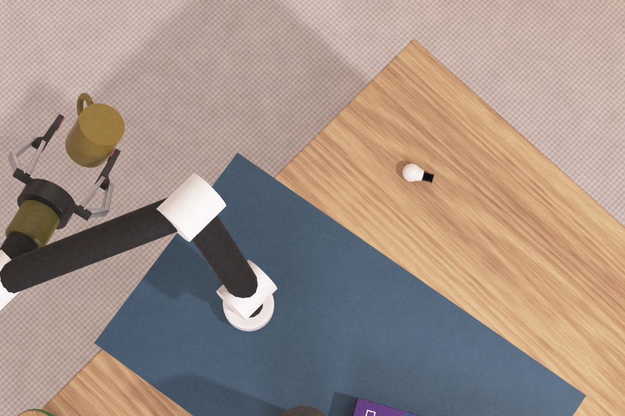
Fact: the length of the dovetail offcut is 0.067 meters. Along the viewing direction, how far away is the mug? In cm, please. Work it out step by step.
Real size ~ 10.0 cm
Opposite edges: (75, 162), (107, 104)
Size in the image = sqrt((107 - 75)**2 + (162 - 104)**2) = 66 px
Focal length ~ 1290 px
Distance from the camera = focal length * real size / size in the image = 1290 * 10.0 / 66 = 195.5 cm
